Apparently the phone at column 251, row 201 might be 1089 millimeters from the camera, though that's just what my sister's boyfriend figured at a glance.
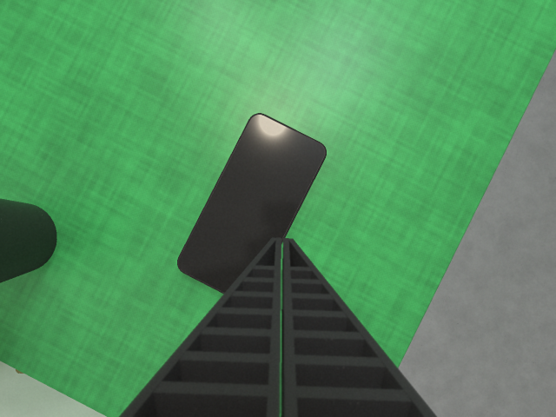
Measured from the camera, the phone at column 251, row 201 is 237 millimeters away.
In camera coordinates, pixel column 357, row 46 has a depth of 247 millimeters.
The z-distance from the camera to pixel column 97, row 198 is 246 millimeters.
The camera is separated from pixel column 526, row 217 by 932 millimeters.
